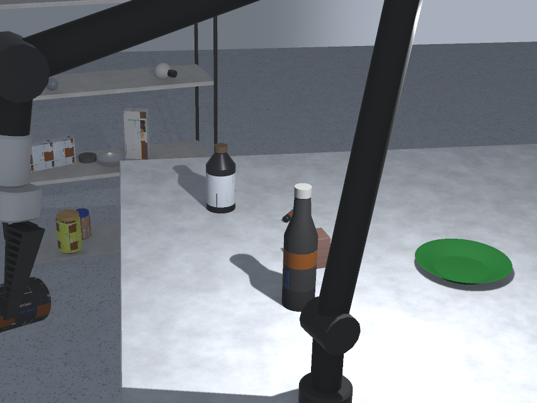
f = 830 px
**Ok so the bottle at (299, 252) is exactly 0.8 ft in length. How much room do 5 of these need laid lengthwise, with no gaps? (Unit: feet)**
4 ft

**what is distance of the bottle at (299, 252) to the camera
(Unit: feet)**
4.9 ft

